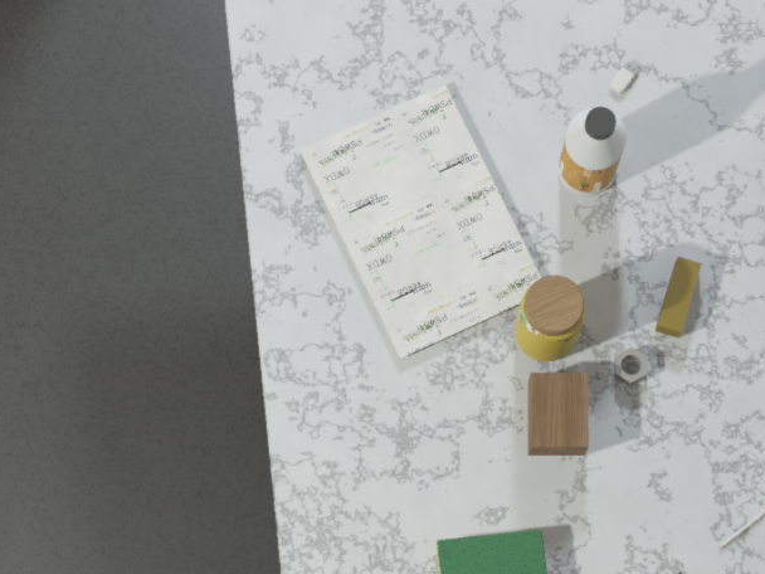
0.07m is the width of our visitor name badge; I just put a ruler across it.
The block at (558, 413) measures 0.06m across.
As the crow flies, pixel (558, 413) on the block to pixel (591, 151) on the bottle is 0.26m.
